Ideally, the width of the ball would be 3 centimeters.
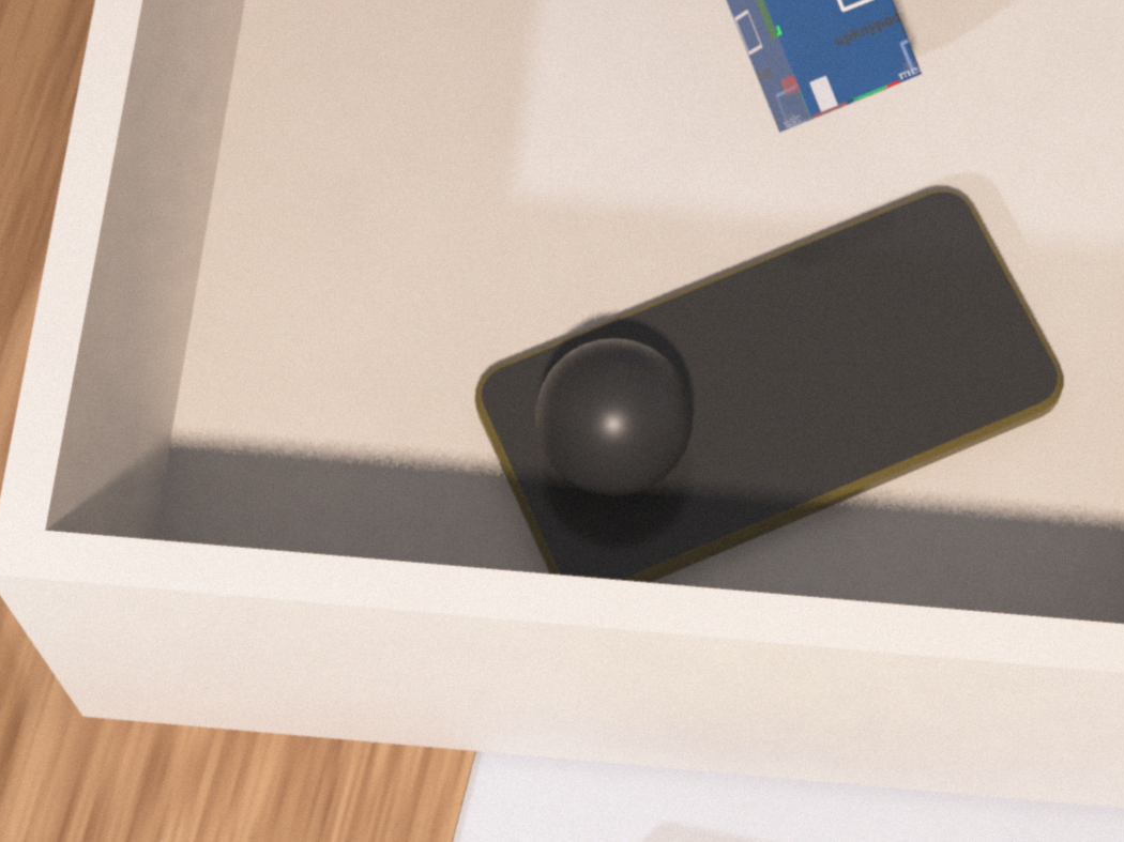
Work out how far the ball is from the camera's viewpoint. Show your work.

Physical span: about 4.2 cm
Edges: (558, 472), (670, 361)
Apparent span = sqrt((670 - 558)^2 + (472 - 361)^2) = 158 px
Focal length: about 2860 px
Depth = focal length * physical span / apparent span = 2860 * 4.2 / 158 = 76.0 cm
